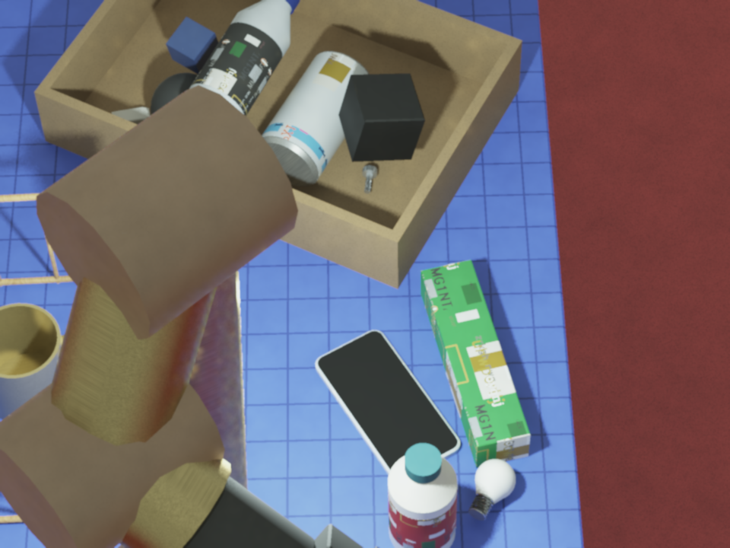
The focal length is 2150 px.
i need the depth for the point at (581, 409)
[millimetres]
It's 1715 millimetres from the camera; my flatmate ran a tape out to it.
1715 millimetres
